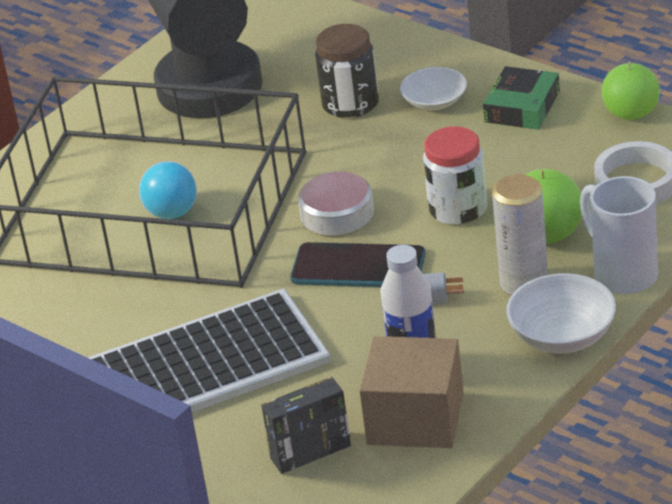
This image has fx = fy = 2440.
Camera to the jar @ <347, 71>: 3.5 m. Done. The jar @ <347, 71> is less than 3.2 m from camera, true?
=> No
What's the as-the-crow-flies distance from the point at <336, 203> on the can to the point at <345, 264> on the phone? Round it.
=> About 0.1 m
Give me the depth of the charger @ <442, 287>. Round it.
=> About 3.2 m
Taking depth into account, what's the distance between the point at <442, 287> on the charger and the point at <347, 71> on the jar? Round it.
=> About 0.5 m
